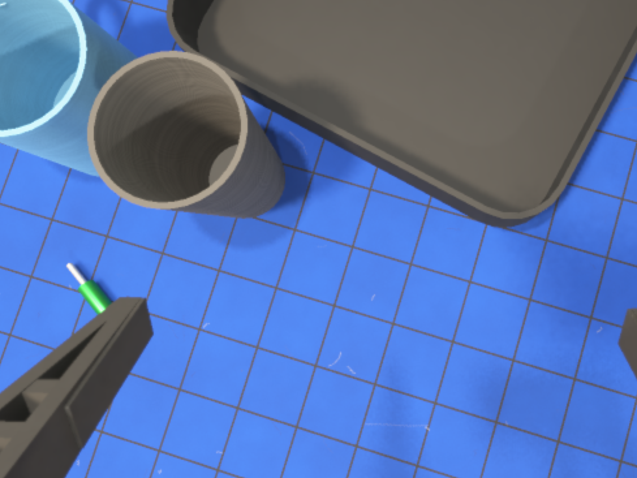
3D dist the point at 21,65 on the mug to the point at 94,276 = 13.4 cm
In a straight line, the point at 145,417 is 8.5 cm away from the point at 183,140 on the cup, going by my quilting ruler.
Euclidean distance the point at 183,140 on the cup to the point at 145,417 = 8.5 cm
